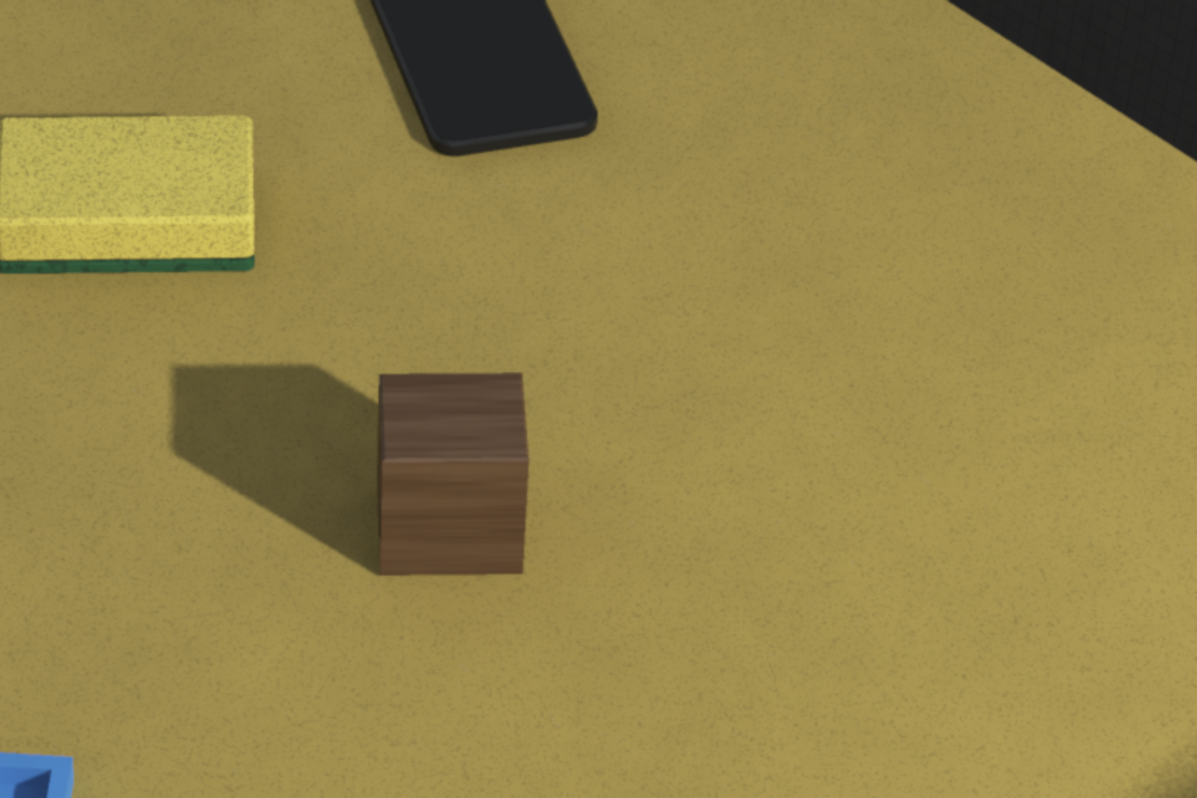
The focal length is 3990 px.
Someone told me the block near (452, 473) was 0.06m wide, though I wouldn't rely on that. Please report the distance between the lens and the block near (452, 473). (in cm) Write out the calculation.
True span ≈ 5.2 cm
Opposite edges: (377, 474), (527, 474)
Apparent span = 527 - 377 = 150 px
Depth = focal length × true span / apparent span = 3990 × 5.2 / 150 = 138.3 cm
